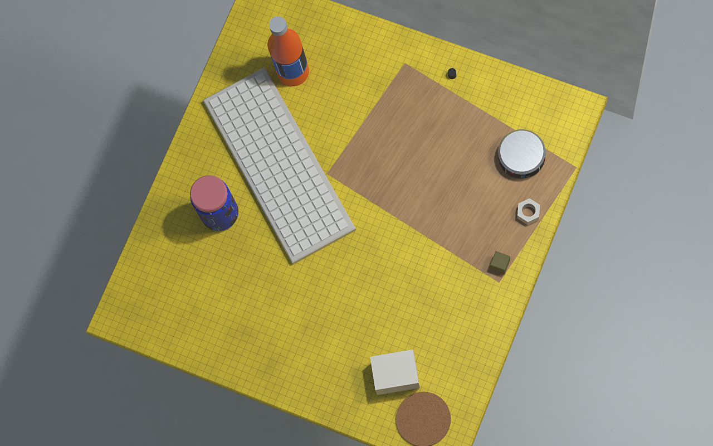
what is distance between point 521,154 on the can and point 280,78 1.5 ft.
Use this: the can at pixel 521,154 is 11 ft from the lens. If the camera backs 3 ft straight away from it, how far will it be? 14 ft.
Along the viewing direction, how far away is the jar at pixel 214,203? 10.7 ft.
